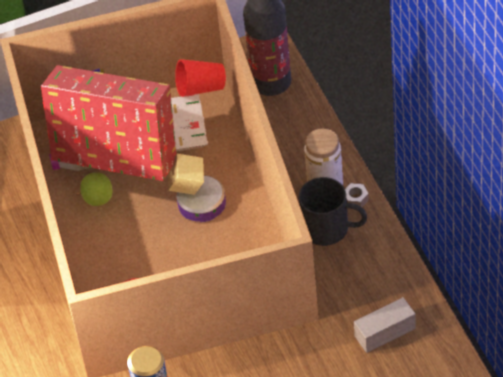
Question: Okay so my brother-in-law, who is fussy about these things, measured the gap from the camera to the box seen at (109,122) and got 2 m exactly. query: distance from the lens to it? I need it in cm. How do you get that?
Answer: Depth = 200.0 cm (given)
Answer: 200.0 cm
